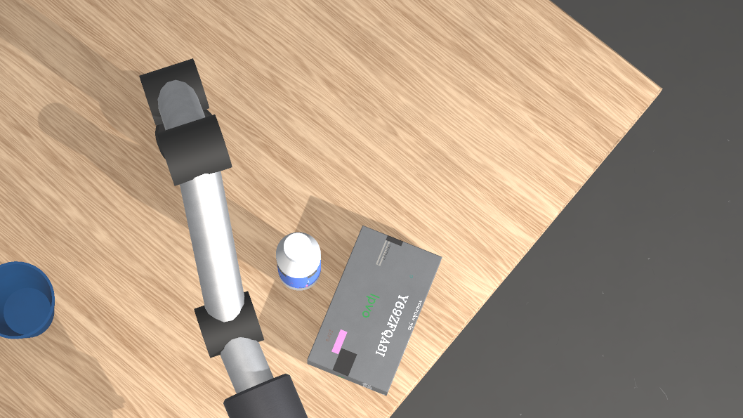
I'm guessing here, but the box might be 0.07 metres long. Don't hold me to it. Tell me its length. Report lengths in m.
0.17 metres
